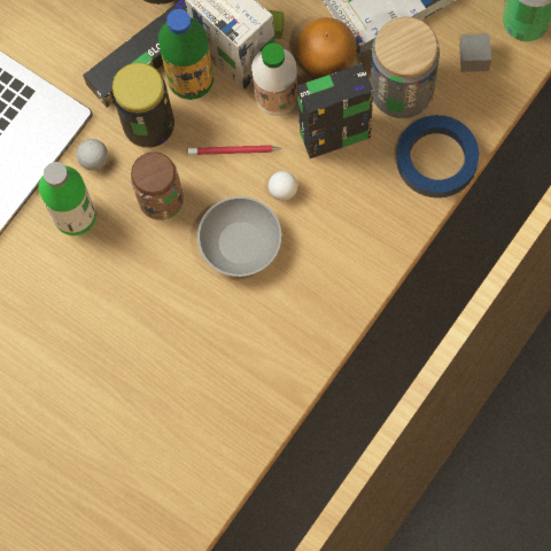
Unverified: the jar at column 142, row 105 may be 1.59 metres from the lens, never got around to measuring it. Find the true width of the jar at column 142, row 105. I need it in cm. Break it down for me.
Depth: about 220.6 cm
Edges: (119, 113), (168, 97)
Size in pixels = sqrt((168 - 119)^2 + (113 - 97)^2) = 52 px
Focal length: about 1690 px
Physical size = depth * size in pixels / focal length = 220.6 * 52 / 1690 = 6.8 cm
